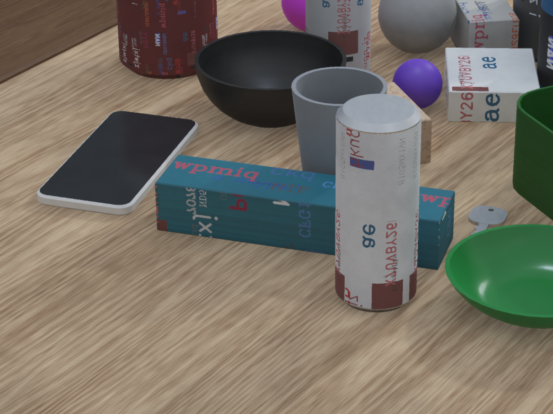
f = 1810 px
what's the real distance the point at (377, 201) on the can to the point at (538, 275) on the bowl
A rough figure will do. 14 centimeters
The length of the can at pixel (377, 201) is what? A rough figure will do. 14 centimeters
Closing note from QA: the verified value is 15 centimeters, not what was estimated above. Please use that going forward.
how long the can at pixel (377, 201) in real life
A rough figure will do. 15 centimeters
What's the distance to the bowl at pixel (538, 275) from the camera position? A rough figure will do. 128 centimeters
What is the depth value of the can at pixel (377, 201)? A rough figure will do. 120 centimeters
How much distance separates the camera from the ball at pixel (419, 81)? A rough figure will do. 151 centimeters
